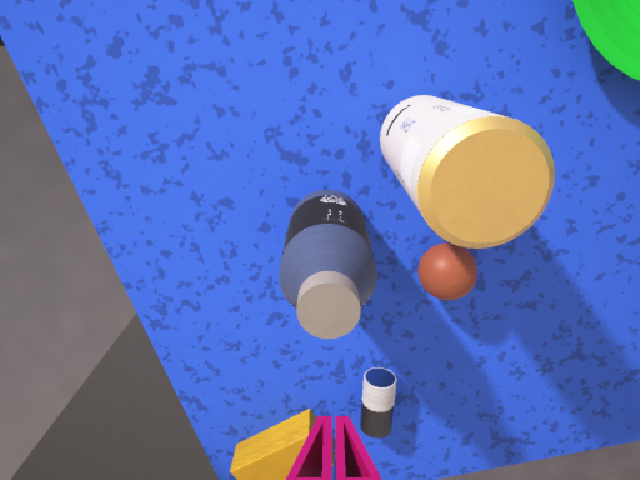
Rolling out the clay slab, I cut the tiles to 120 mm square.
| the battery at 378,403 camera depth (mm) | 344 |
